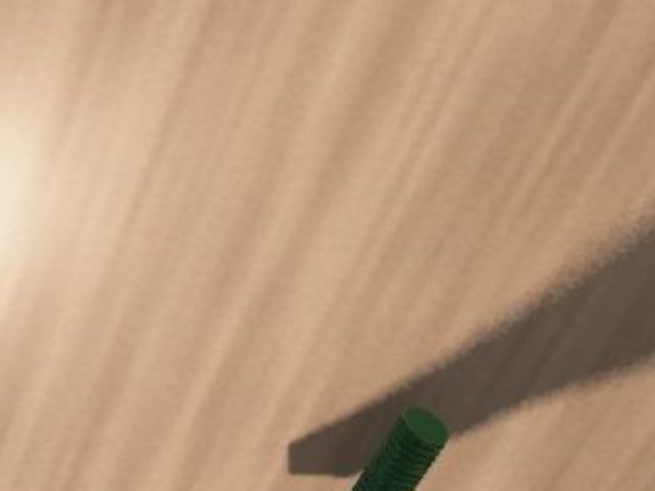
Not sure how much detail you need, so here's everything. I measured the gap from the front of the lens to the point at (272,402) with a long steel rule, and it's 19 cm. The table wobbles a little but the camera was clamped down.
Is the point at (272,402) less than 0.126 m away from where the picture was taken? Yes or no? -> No.
